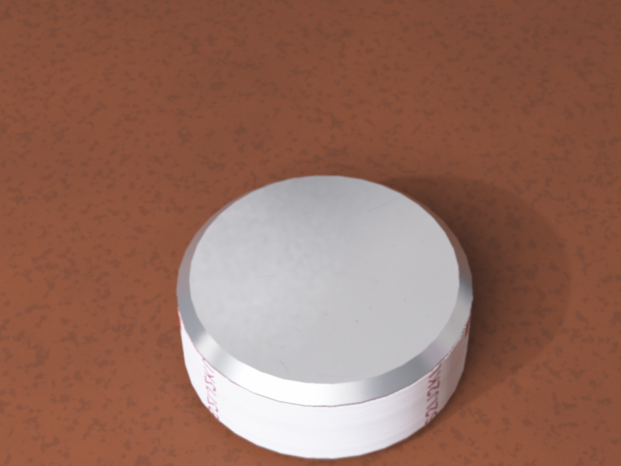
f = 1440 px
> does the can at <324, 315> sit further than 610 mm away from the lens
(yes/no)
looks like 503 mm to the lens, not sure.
no
